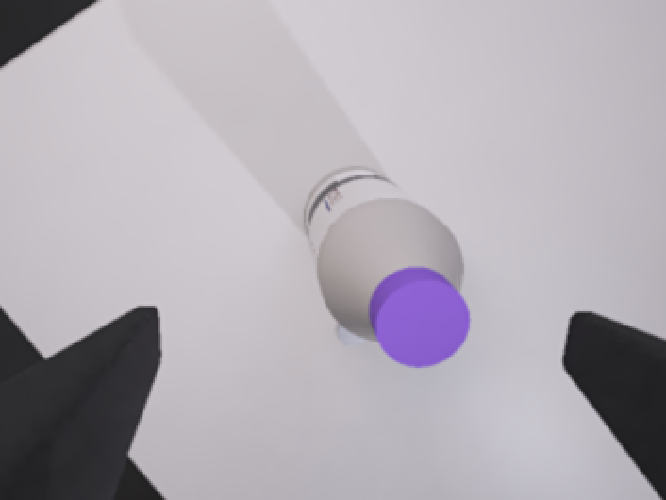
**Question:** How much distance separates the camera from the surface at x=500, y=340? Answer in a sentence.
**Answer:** The range from the camera to the surface at x=500, y=340 is 34.8 centimeters.

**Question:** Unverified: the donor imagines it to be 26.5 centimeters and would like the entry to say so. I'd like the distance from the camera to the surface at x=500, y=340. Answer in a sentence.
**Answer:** The depth of the surface at x=500, y=340 is 34.8 centimeters.

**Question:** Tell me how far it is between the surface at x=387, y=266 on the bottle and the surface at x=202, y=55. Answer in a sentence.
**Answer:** The Euclidean distance from the surface at x=387, y=266 on the bottle to the surface at x=202, y=55 measures 16.5 centimeters.

